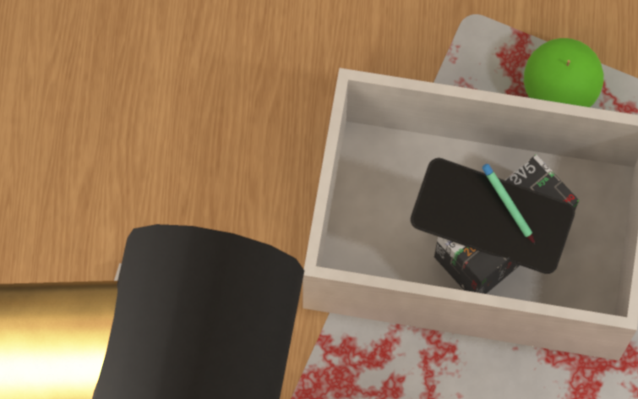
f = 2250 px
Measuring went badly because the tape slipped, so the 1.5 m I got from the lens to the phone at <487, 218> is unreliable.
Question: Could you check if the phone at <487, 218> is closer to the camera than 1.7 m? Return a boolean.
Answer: false

